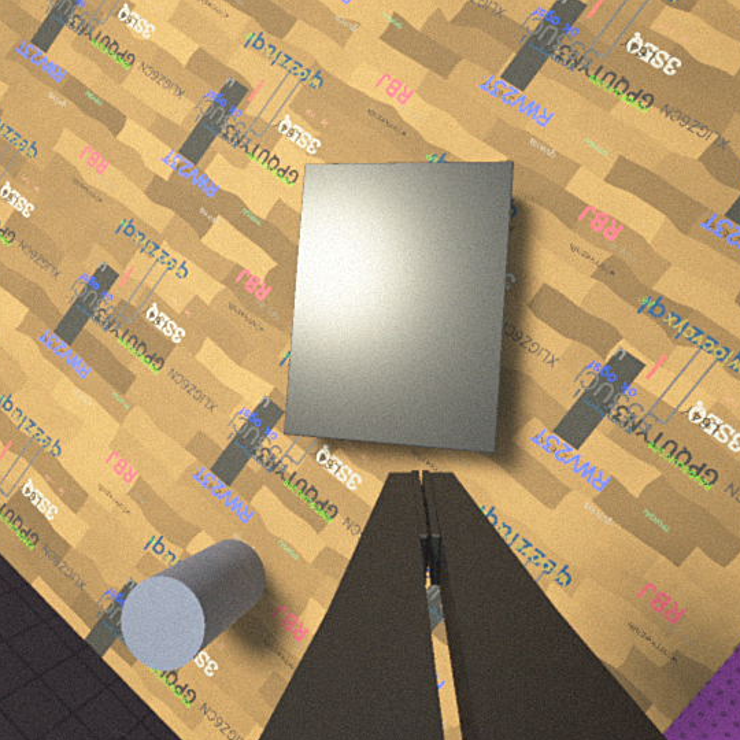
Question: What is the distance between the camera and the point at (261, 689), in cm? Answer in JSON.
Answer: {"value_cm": 37}

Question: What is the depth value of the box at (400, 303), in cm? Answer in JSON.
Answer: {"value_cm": 31.8}

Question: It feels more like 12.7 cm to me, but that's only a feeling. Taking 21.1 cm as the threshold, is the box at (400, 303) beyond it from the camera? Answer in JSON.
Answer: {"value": true}

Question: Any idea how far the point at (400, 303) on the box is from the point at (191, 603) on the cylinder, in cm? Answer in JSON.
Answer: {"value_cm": 19.6}

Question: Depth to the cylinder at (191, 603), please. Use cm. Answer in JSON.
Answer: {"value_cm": 29.5}

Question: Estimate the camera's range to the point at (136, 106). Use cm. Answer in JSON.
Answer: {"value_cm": 41.3}

